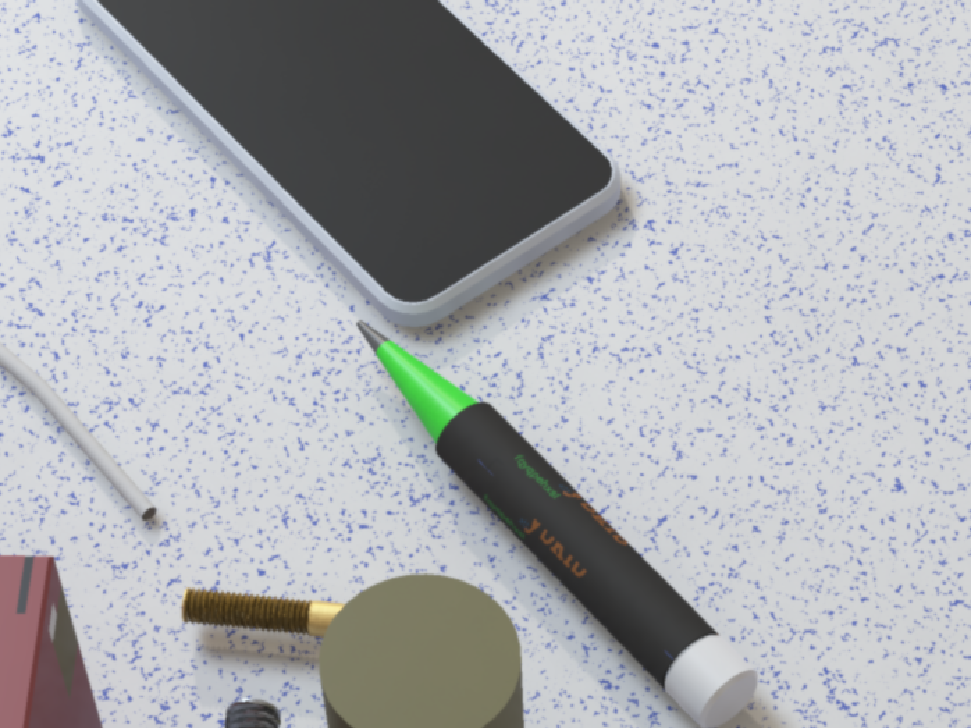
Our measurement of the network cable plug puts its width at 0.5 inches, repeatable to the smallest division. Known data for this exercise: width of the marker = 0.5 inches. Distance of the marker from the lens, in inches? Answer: 19.9 inches
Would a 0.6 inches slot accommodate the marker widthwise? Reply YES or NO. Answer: YES
